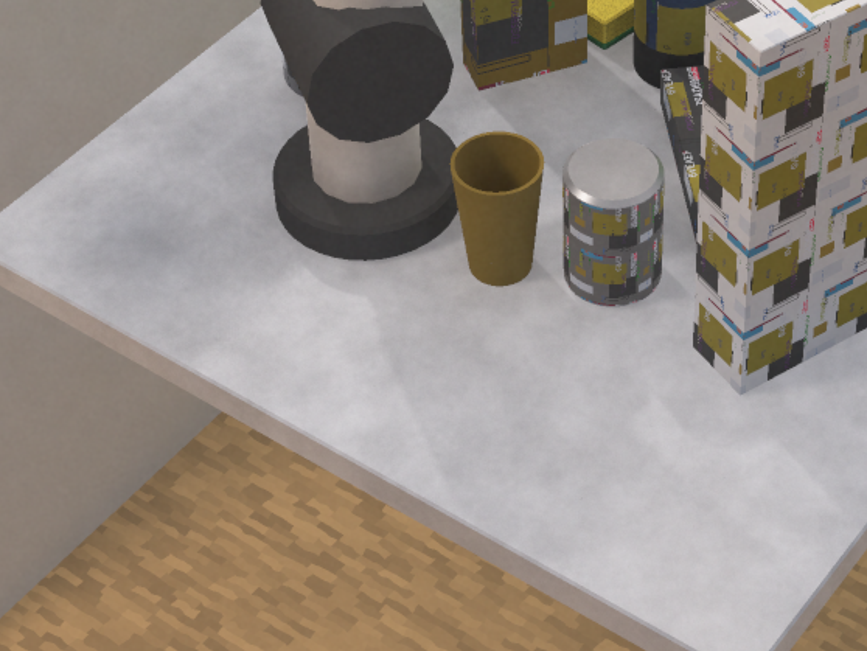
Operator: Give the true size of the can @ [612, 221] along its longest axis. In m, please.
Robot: around 0.12 m
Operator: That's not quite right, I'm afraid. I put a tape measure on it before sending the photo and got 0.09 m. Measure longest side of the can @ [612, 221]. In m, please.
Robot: 0.09 m
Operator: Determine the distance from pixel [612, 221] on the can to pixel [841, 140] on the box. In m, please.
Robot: around 0.14 m
